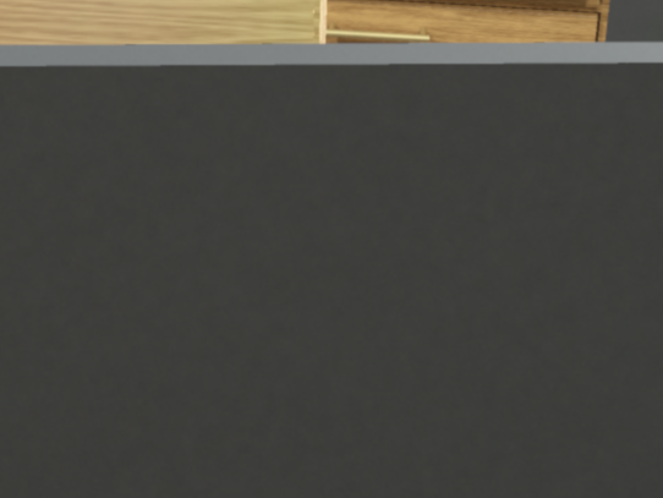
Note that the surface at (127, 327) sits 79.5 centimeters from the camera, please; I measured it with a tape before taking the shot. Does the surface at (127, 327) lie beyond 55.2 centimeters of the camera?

Yes

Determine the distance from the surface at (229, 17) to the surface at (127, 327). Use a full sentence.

The straight-line distance between the surface at (229, 17) and the surface at (127, 327) is 45.4 centimeters.

